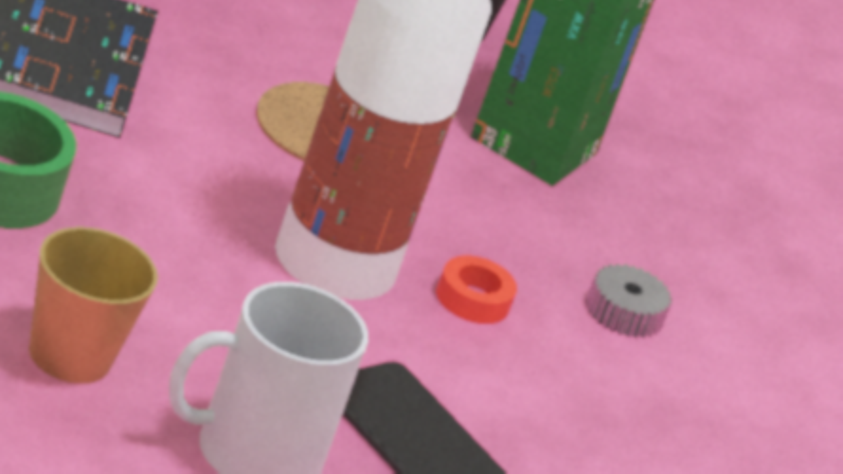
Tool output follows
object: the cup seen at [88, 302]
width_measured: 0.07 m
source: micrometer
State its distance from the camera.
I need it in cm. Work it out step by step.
Real span = 7.0 cm (your figure)
Opposite edges: (34, 300), (141, 312)
Span in pixels = √((141 − 34)² + (312 − 300)²) = 108 px
Focal length ≈ 5660 px
Distance = focal length × real span / span in pixels = 5660 × 7.0 / 108 = 366.9 cm
